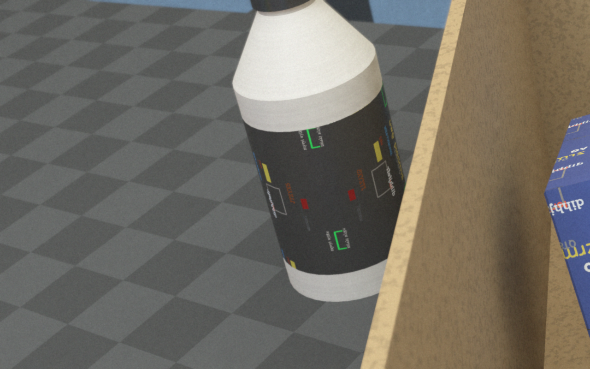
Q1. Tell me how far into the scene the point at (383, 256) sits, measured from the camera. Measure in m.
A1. 0.541 m.

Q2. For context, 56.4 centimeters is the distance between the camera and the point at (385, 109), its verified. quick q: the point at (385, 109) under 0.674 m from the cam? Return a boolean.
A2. true

